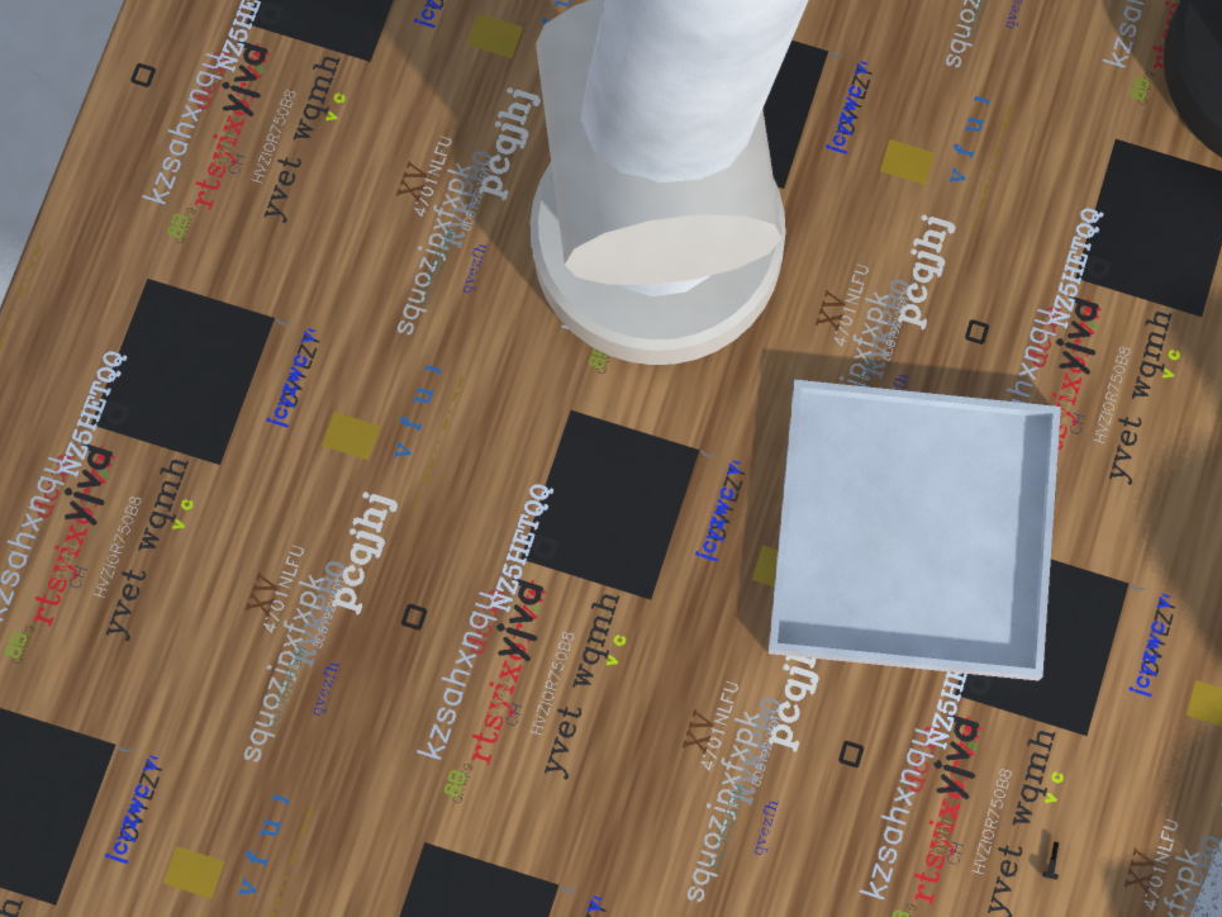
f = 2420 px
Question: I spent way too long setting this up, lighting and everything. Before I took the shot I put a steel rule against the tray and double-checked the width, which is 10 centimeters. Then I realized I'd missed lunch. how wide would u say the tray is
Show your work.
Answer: Physical size ~ 10.0 cm (from the question)
So the width is 10.0 cm.
